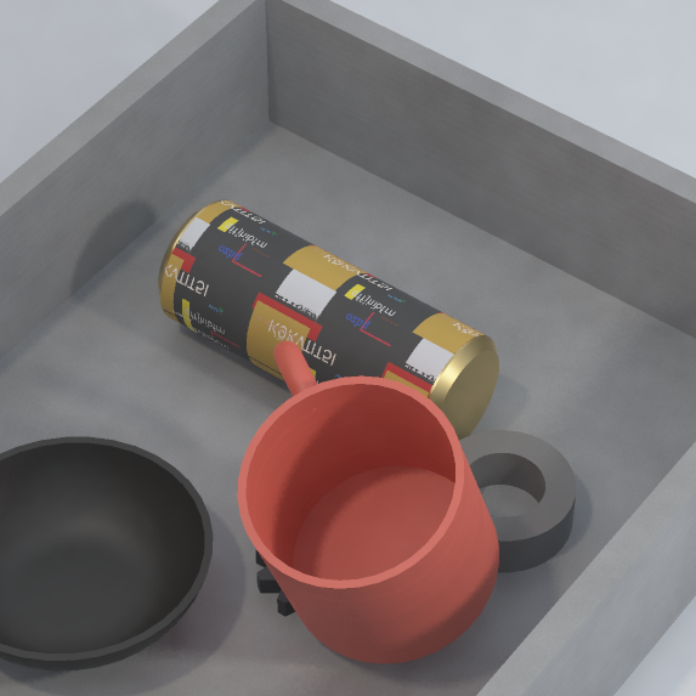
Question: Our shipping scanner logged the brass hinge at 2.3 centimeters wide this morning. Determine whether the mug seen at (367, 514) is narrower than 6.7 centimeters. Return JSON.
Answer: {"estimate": false}

